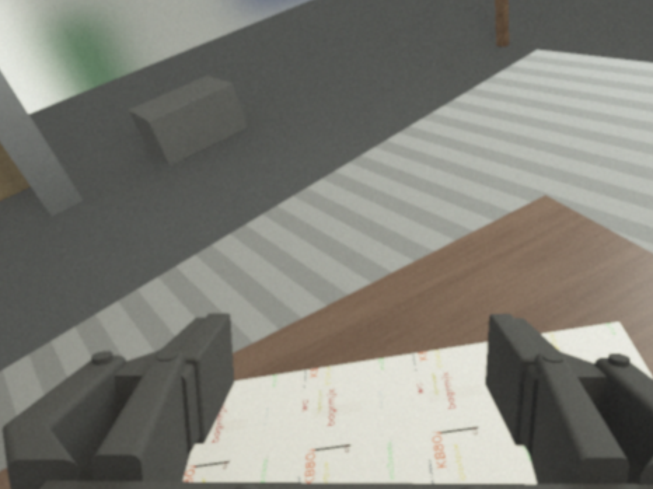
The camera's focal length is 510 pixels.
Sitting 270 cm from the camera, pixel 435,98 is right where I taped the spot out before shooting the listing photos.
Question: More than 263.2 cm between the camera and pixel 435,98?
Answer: Yep.

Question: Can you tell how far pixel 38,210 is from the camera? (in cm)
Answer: 271.6 cm.

